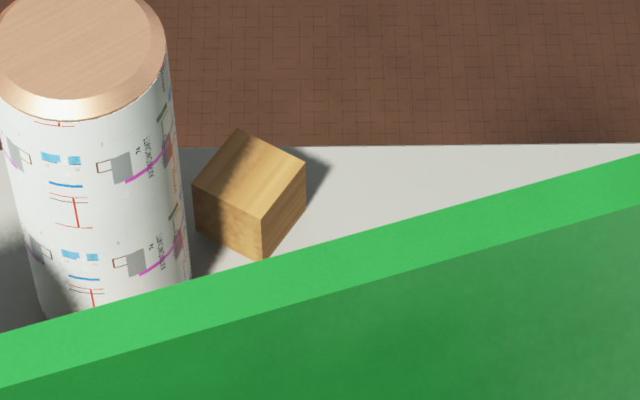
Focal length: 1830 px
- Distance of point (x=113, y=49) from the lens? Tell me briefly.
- I'd estimate 524mm.
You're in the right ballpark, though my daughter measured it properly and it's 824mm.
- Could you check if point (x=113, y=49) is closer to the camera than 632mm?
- Nope.
